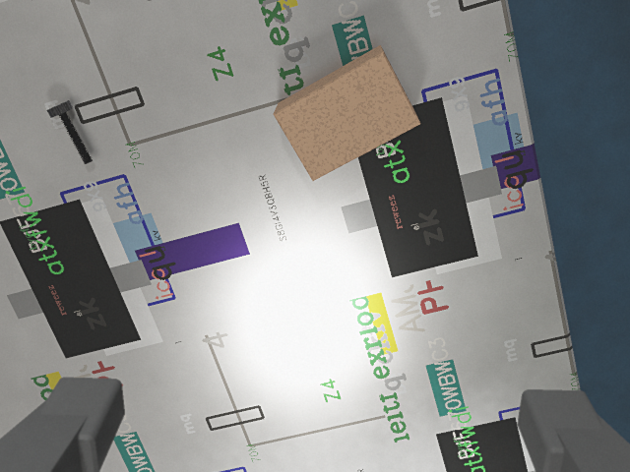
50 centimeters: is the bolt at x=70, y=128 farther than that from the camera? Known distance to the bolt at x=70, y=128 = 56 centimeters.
yep

